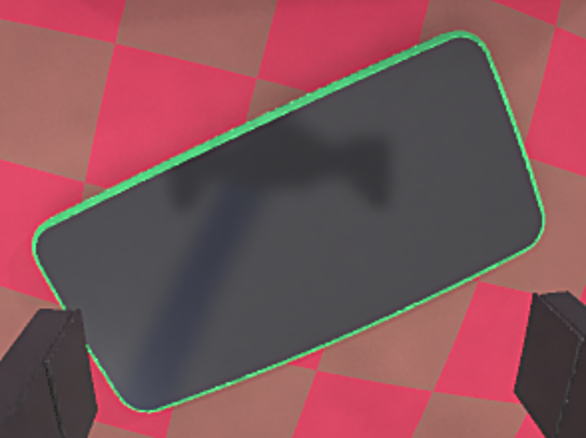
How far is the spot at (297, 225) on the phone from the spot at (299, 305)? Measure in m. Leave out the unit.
0.026
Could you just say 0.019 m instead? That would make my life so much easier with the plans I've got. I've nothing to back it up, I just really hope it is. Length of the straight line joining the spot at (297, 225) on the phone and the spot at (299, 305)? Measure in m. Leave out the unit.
0.026
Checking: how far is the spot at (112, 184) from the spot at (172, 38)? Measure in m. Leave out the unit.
0.048
